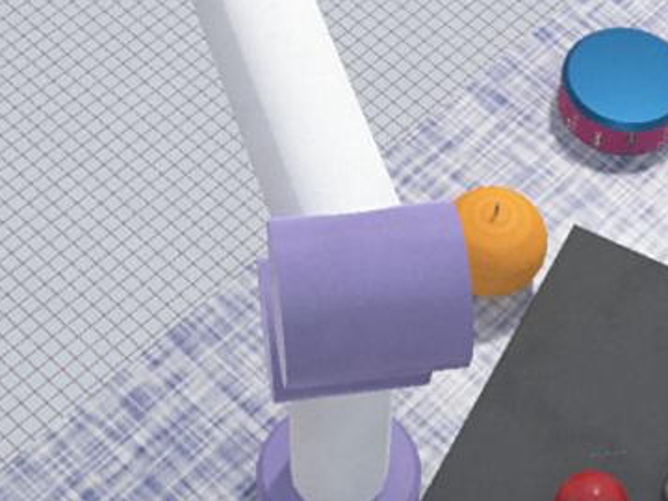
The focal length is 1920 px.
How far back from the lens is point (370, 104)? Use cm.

That's 205.4 cm.

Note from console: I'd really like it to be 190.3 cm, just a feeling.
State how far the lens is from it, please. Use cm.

Point (370, 104) sits about 205.4 cm away.

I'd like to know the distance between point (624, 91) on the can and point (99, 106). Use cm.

They're about 93.9 cm apart.

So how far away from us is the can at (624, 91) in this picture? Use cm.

Somewhere near 121.6 cm.

